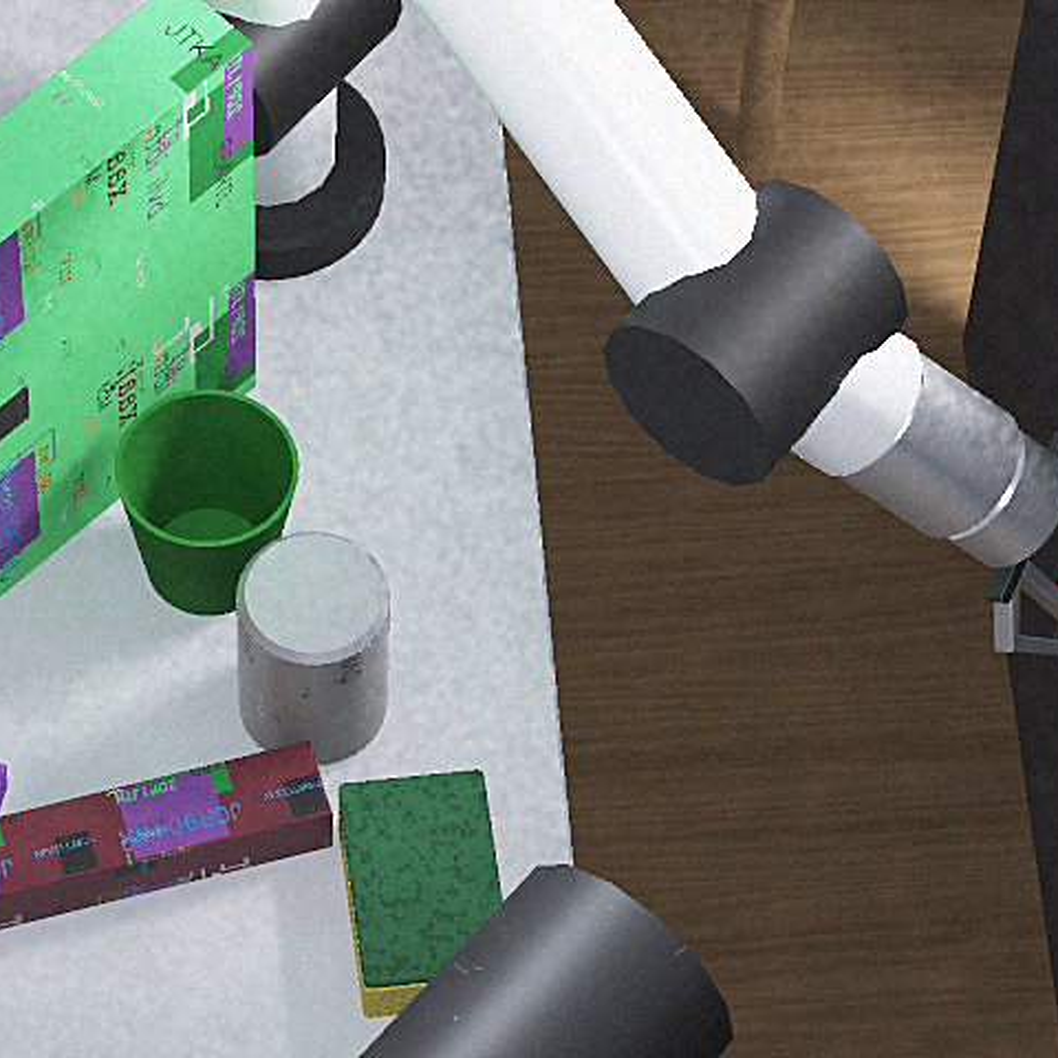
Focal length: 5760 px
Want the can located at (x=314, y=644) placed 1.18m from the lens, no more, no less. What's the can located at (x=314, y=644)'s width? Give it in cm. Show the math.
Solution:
Depth ≈ 277.3 cm
Edge pixels: (239, 649), (389, 649)
Apparent span = 389 - 239 = 150 px
Physical span = depth · apparent span / focal length = 277.3 · 150 / 5760 = 7.2 cm
